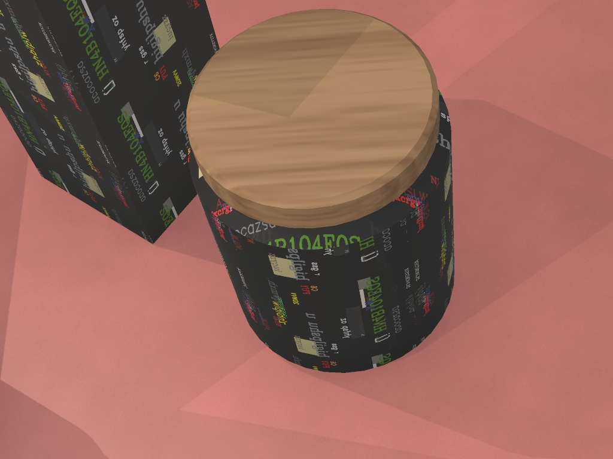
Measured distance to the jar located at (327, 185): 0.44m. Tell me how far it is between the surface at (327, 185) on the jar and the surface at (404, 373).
0.166m
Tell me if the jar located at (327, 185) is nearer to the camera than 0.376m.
no
